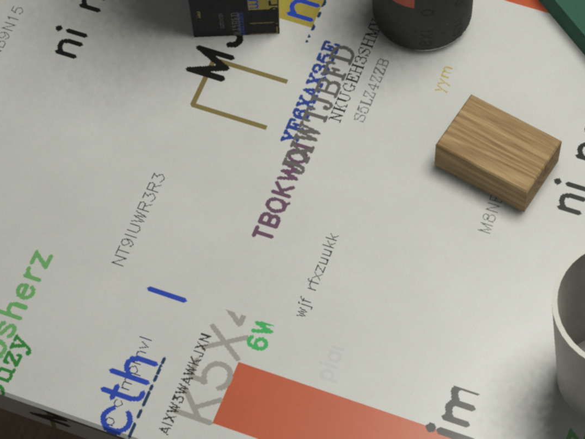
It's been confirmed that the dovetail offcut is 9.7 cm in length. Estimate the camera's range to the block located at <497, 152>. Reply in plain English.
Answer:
112.8 cm, roughly.
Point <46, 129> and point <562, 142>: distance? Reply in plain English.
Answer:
That's roughly 33.3 cm.
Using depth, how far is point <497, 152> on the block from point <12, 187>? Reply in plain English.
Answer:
About 30.8 cm, straight-line.
